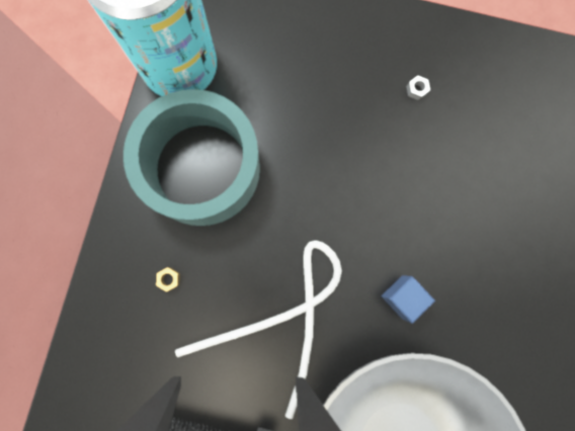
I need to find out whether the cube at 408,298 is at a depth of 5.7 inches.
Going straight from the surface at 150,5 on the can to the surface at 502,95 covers 11.7 inches.
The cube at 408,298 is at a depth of 11.9 inches.
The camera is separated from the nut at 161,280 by 12.3 inches.
